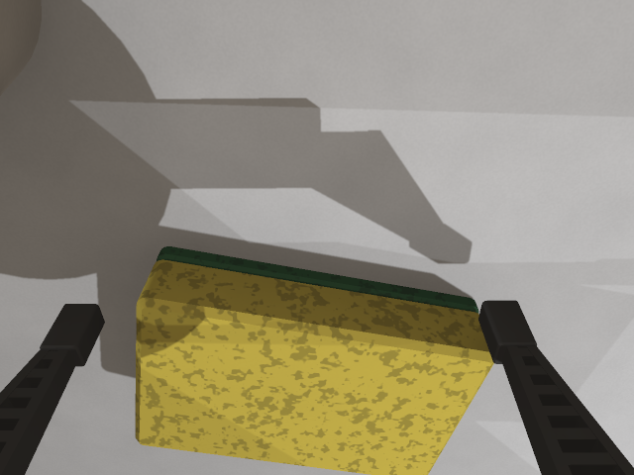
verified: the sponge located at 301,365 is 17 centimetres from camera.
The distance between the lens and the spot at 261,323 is 16 centimetres.
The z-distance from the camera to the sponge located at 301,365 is 17 centimetres.
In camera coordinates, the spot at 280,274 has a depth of 18 centimetres.
